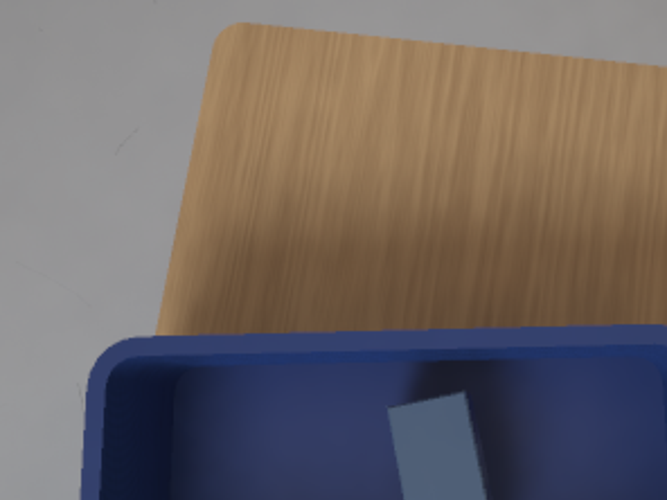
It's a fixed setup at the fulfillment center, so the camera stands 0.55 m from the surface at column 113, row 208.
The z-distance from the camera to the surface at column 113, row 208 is 0.55 m.
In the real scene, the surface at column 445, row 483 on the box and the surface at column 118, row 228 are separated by 0.244 m, point to point.
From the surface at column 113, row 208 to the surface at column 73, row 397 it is 0.109 m.
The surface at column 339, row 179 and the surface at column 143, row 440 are 0.175 m apart.
